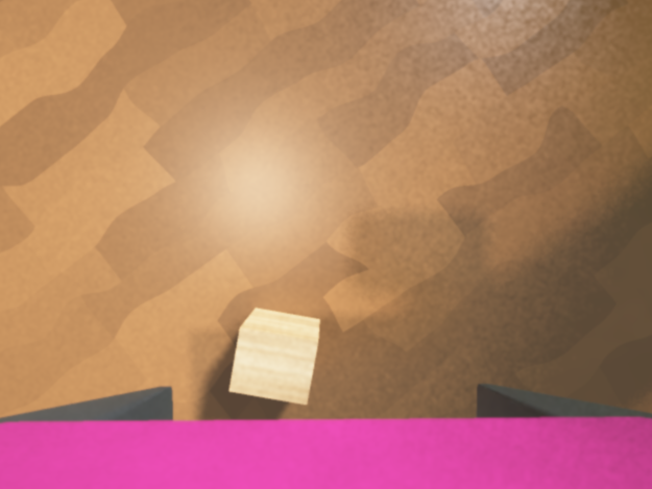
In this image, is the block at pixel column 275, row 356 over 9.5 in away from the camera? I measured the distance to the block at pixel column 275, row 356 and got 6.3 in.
No

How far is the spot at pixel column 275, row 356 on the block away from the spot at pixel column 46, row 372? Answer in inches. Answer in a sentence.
It comes to 4.3 in.

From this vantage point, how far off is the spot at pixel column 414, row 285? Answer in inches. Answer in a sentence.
It's 7.6 in away.

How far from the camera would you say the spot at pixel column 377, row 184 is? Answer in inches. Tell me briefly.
Depth: 7.5 in.

